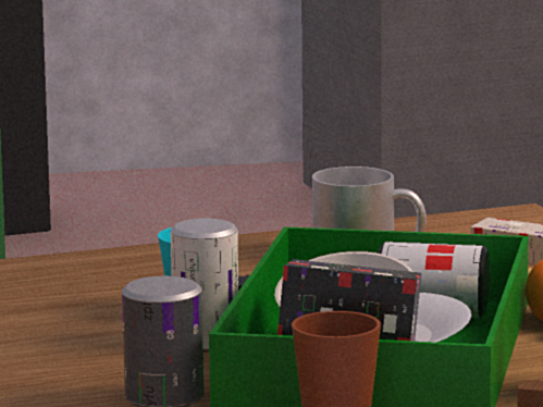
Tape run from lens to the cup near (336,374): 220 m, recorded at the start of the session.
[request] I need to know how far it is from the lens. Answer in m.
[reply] Roughly 2.26 m. The 220 m figure must have the wrong number or unit.
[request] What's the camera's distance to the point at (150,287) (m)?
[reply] roughly 2.39 m
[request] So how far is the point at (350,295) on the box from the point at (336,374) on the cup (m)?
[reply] roughly 0.14 m
